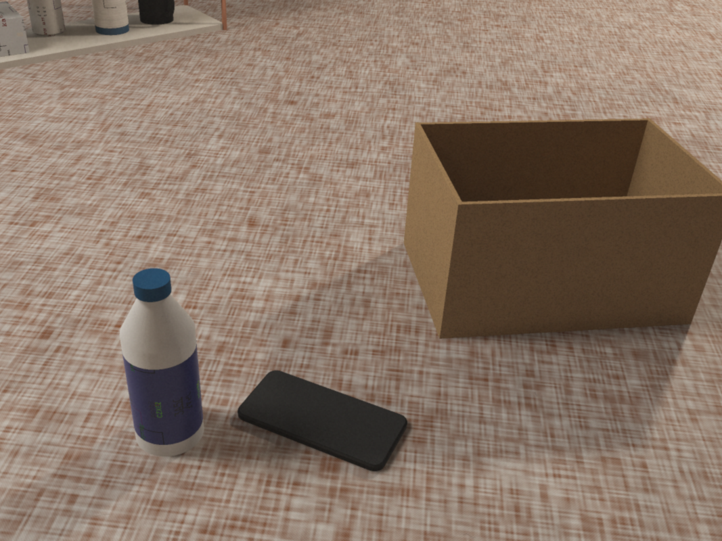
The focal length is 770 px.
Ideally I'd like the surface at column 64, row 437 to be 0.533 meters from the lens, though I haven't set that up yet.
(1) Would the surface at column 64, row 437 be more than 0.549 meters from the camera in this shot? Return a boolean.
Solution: true
